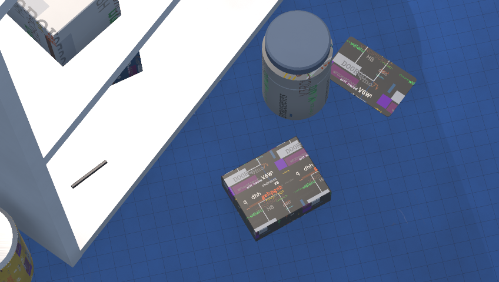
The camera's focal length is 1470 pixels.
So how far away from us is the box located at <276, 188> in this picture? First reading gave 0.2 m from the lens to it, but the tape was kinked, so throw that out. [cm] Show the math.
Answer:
Physical span ≈ 9.1 cm
Opposite edges: (236, 209), (315, 166)
Span in pixels = sqrt((315 - 236)^2 + (209 - 166)^2) = 90 px
Distance from the camera = focal length * physical span / span in pixels = 1470 * 9.1 / 90 = 148.6 cm
